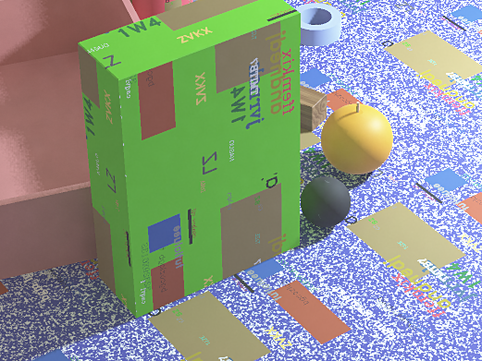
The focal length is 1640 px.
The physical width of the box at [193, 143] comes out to 0.17 meters.
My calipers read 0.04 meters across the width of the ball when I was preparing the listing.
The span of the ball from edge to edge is 0.04 meters.
